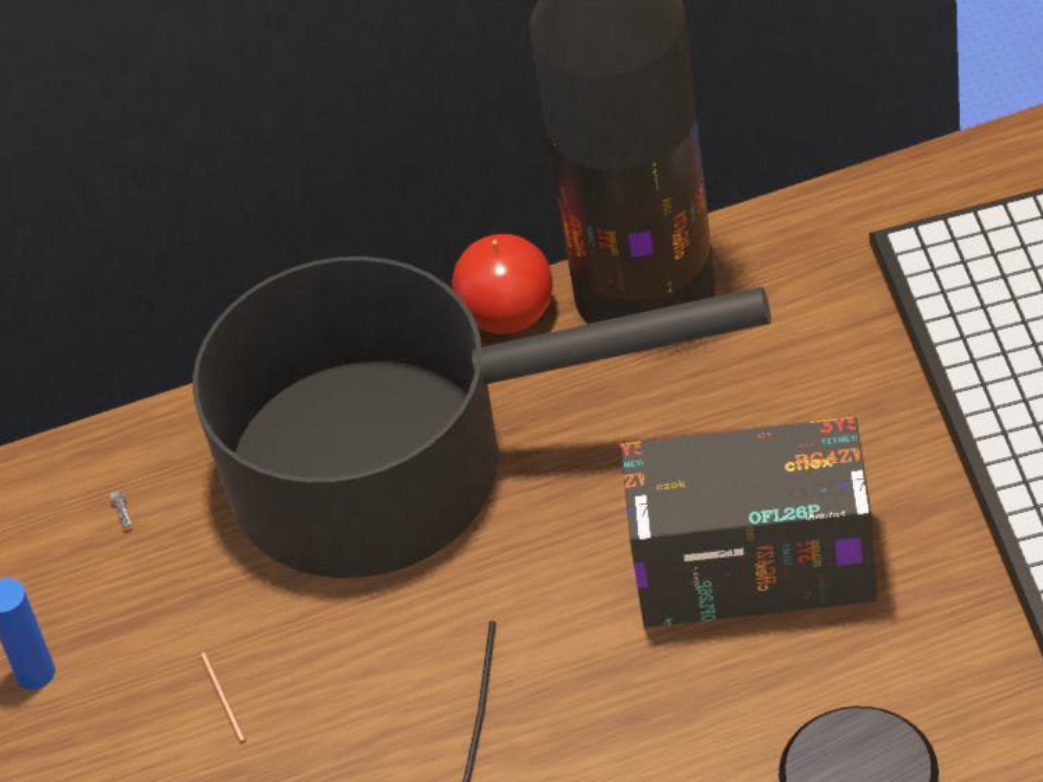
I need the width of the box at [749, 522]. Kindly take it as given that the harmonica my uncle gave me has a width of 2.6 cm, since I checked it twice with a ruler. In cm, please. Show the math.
Distance ~ 180.4 cm
Edge pixels: (630, 536), (870, 508)
Size in the image = sqrt((870 - 630)**2 + (536 - 508)**2) = 242 px
Focal length ~ 3290 px
Physical size = distance * size in the image / focal length = 180.4 * 242 / 3290 = 13.3 cm
